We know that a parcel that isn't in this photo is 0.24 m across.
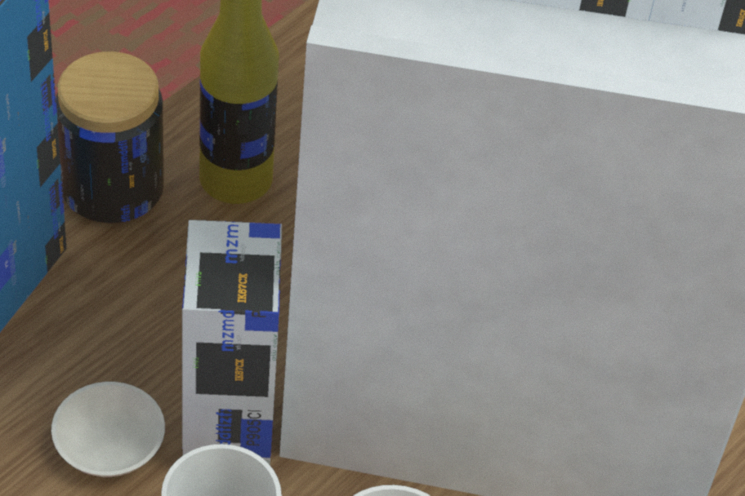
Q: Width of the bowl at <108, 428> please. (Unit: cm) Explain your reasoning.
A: Depth ≈ 136.2 cm
Edge pixels: (51, 429), (164, 429)
Size in pixels = 164 - 51 = 113 px
Focal length ≈ 1900 px
True size = depth × size in pixels / focal length = 136.2 × 113 / 1900 = 8.1 cm
